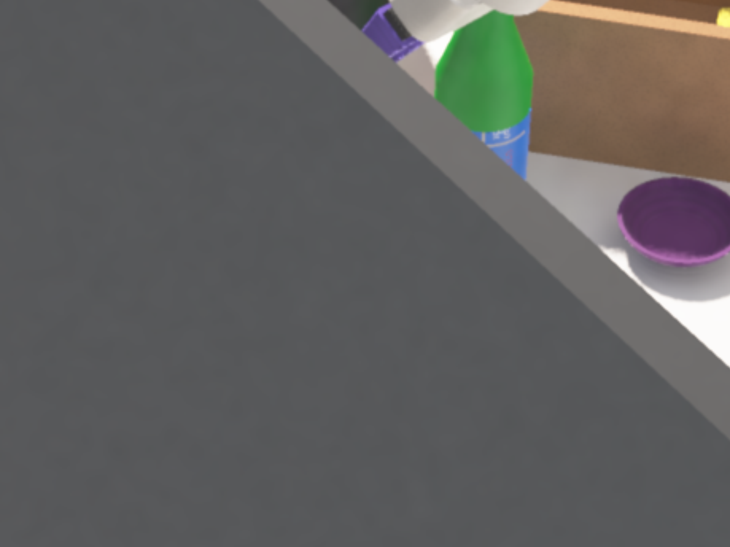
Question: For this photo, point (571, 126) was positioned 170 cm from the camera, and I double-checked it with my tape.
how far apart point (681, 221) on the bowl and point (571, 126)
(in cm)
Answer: 9.8 cm

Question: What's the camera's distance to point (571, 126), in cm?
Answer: 170 cm

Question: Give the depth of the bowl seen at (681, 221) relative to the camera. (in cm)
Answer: 166.9 cm

